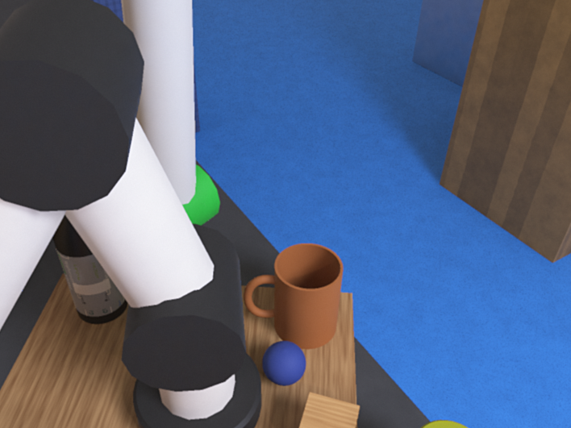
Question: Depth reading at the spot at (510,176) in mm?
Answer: 1876 mm

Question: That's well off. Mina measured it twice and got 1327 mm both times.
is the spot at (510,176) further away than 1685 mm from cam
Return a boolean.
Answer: false

